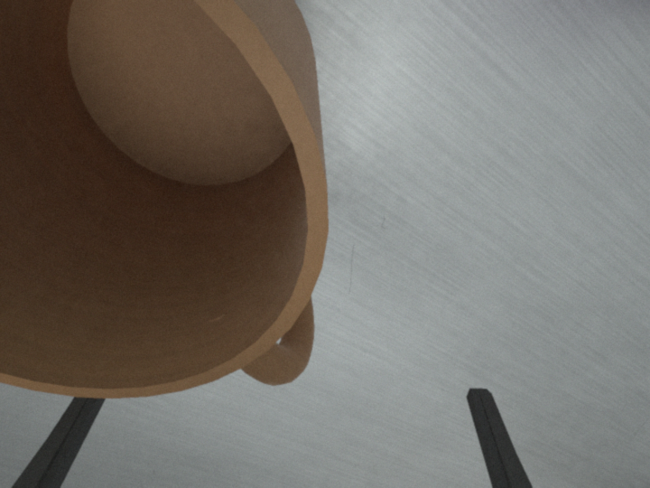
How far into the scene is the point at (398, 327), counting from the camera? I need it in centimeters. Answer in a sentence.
In camera coordinates, the point at (398, 327) has a depth of 20.1 centimetres.
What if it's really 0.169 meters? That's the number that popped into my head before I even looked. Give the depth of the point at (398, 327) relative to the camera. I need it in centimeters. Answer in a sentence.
The range from the camera to the point at (398, 327) is 20.1 centimetres.
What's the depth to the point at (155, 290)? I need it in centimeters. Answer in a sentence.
The point at (155, 290) sits 10 centimetres from the camera.
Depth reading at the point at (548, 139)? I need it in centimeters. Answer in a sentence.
The camera is separated from the point at (548, 139) by 14.8 centimetres.
